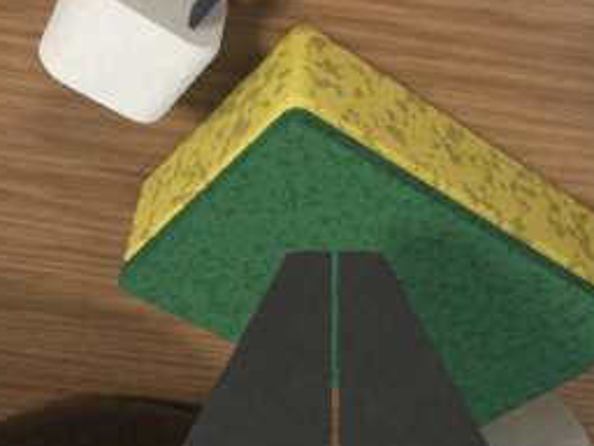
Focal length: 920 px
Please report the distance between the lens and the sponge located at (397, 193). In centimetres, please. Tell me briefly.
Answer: 17.8 centimetres.
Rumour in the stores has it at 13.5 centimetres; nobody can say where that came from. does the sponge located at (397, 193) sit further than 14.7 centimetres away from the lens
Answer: yes
